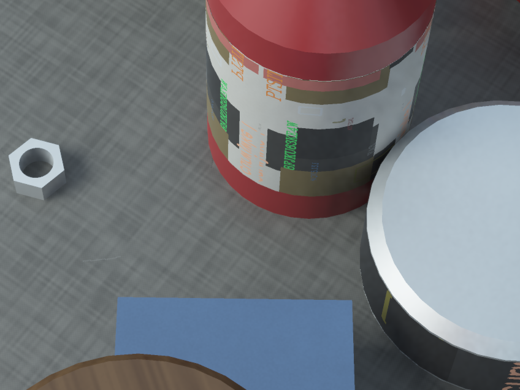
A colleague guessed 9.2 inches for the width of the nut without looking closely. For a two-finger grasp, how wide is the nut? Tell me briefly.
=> 0.6 inches or so.
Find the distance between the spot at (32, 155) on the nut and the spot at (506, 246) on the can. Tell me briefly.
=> Straight line: 6 inches.
